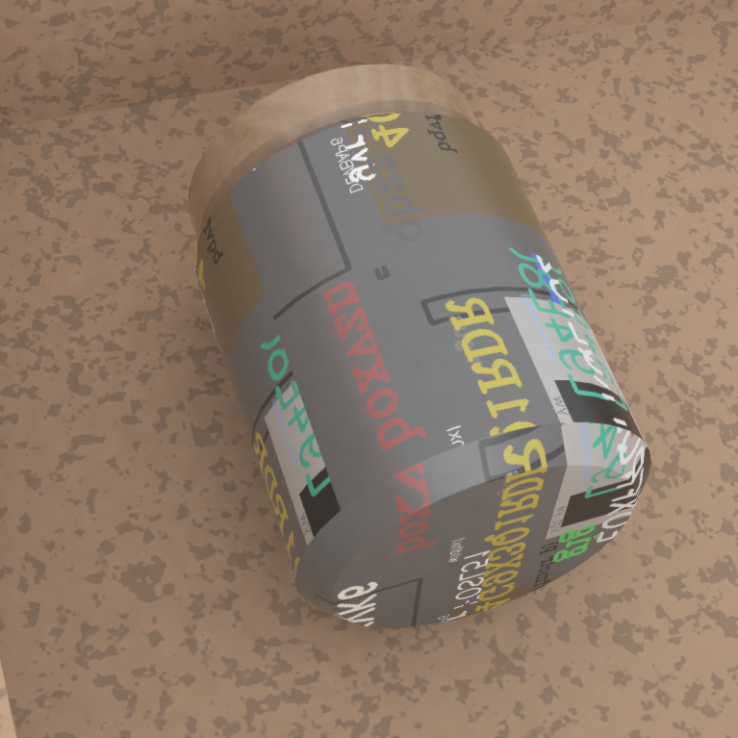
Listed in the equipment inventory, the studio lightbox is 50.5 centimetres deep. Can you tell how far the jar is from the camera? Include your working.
Real size ≈ 7.6 cm
Edge pixels: (234, 396), (570, 286)
Apparent size = √((570 - 234)² + (396 - 286)²) = 354 px
Focal length ≈ 1580 px
Depth = focal length × real size / apparent size = 1580 × 7.6 / 354 = 33.9 cm
